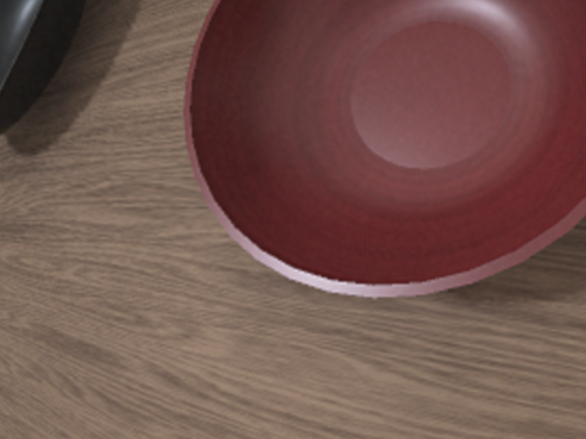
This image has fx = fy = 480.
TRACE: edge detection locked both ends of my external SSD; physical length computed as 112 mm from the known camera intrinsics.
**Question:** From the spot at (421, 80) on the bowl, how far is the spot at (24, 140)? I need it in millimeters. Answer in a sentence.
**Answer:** A string stretched from the spot at (421, 80) on the bowl to the spot at (24, 140) would measure 290 mm.

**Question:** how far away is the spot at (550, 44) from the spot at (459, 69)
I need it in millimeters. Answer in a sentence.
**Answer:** Taking depth into account, the spot at (459, 69) and the spot at (550, 44) are 33 mm apart.

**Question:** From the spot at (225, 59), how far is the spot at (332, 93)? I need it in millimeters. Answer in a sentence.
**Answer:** A string stretched from the spot at (225, 59) to the spot at (332, 93) would measure 43 mm.

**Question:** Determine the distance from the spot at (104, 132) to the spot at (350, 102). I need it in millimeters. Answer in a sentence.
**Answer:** Measured point to point, the spot at (104, 132) and the spot at (350, 102) are 155 mm apart.

